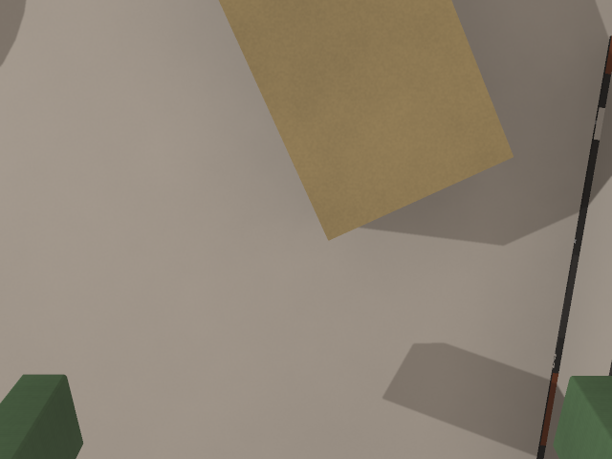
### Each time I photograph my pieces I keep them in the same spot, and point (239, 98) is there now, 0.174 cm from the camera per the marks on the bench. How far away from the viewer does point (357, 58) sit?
0.137 m

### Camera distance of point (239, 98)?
It looks closer to 0.174 m, so I'd double-check that 0.174 cm.

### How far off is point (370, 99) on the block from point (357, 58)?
0.011 m

